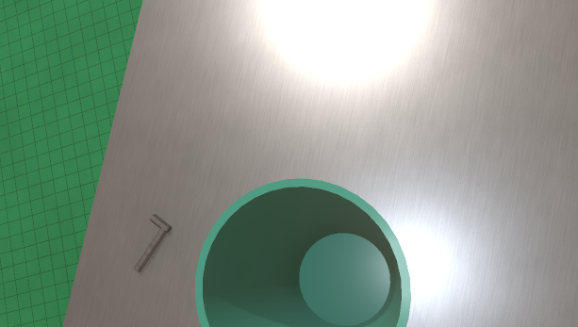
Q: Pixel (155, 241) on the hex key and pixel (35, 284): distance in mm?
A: 90
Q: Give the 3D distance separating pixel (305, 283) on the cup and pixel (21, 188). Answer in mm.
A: 200
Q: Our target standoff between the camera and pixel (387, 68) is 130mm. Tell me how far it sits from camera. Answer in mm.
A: 329
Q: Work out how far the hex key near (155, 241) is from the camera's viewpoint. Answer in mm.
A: 341
